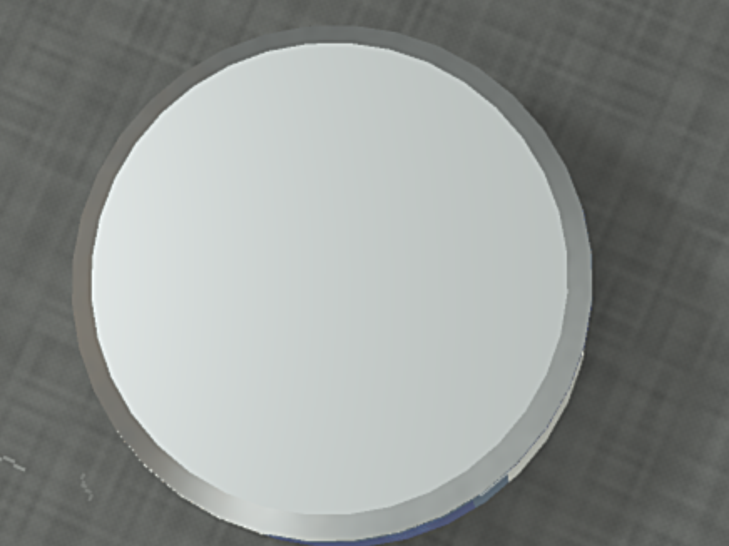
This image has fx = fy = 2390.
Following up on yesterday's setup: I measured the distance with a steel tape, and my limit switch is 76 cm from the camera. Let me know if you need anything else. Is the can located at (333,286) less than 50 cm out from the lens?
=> yes
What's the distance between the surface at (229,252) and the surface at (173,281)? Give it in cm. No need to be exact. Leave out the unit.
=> 1
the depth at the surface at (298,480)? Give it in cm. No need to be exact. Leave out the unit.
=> 38
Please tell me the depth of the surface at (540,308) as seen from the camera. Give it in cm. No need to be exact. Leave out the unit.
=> 38
